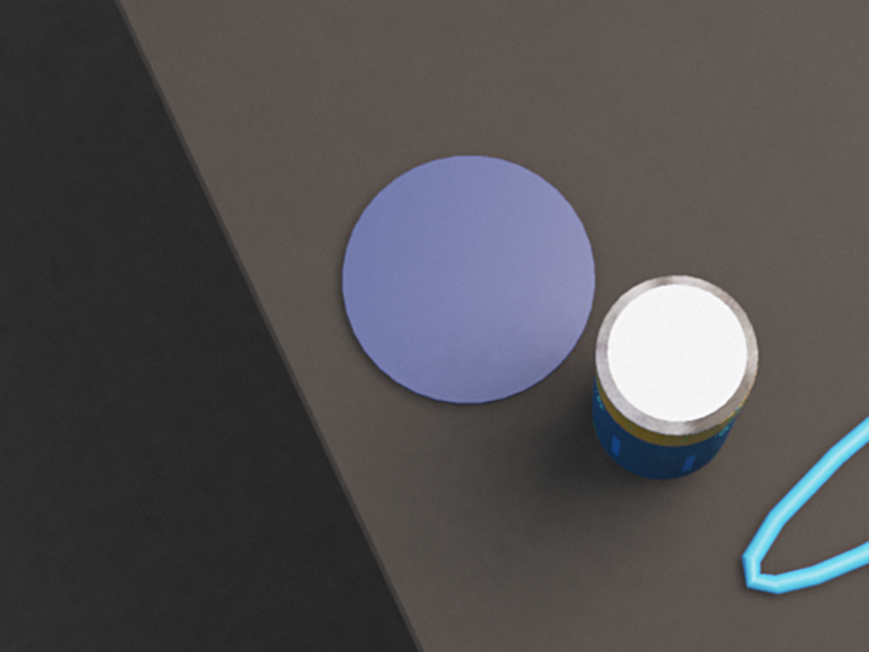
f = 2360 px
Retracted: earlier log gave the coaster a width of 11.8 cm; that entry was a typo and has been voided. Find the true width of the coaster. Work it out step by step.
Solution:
Depth ~ 91.3 cm
Edge pixels: (344, 280), (594, 280)
Apparent size = 594 - 344 = 250 px
Actual size = depth * apparent size / focal length = 91.3 * 250 / 2360 = 9.7 cm
